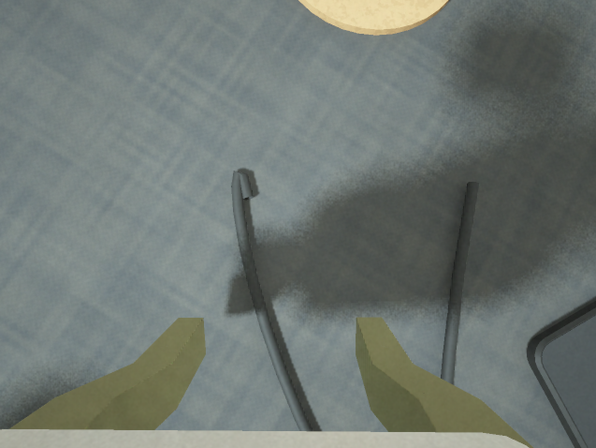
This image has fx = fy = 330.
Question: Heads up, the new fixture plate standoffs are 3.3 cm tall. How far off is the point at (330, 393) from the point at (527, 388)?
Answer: Approximately 9.4 cm

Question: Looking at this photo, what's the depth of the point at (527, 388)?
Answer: Approximately 15.6 cm

